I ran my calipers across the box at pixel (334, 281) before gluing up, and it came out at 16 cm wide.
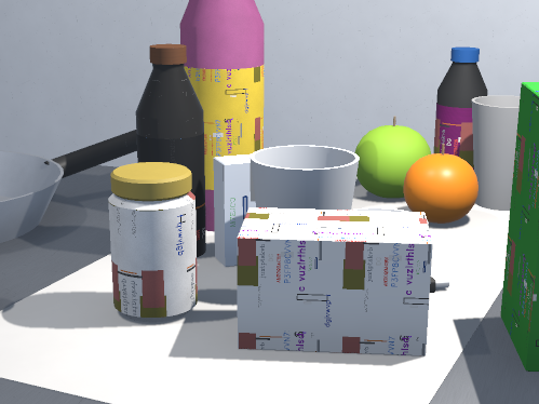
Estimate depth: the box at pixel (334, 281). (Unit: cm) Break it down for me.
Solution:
Real size = 16.0 cm (given)
Edges: (236, 276), (429, 284)
Apparent size = √((429 − 236)² + (284 − 276)²) = 193 px
Focal length ≈ 950 px
Distance = focal length × real size ÷ apparent size = 950 × 16.0 ÷ 193 = 78.8 cm
